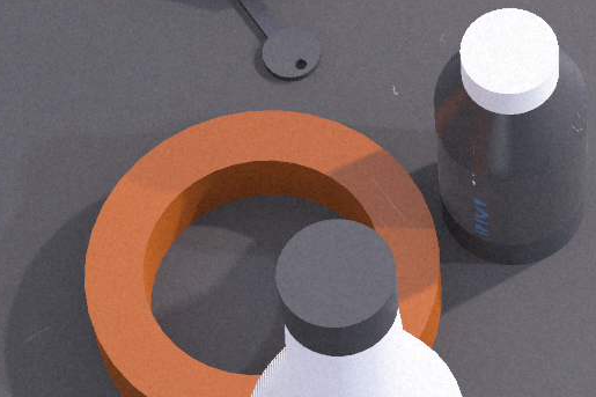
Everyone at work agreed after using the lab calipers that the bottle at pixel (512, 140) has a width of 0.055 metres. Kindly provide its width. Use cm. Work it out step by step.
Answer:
True size ≈ 5.5 cm (given)
No estimate is needed, so the answer is 5.5 cm.
